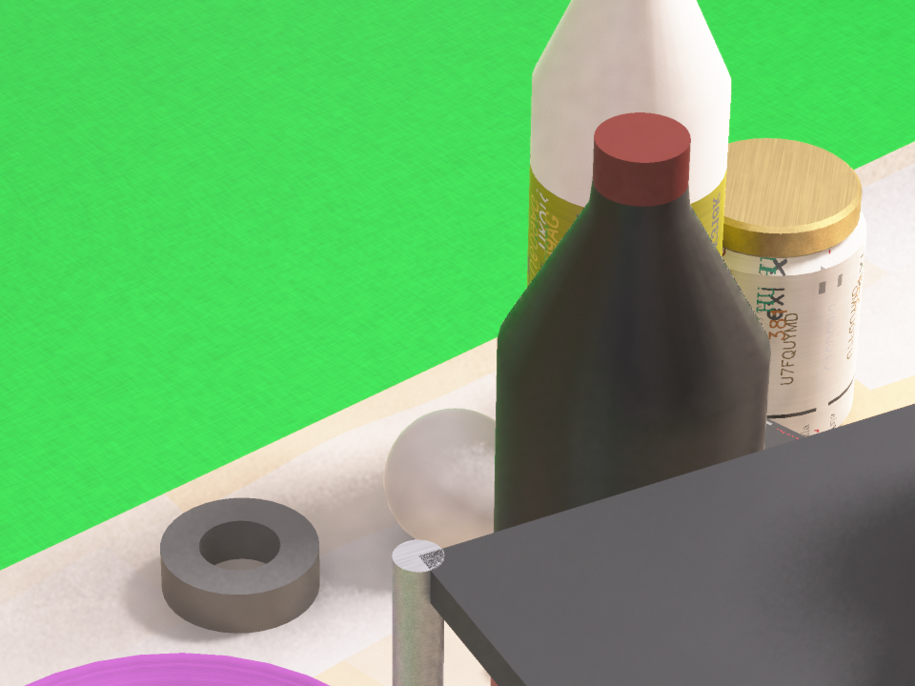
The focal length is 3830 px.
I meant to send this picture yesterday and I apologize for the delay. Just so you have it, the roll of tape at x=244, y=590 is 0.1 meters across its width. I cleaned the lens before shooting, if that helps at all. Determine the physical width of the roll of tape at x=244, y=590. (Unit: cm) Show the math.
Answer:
True size = 10.0 cm (from the question)
There's nothing to calculate: the width is 10.0 cm.
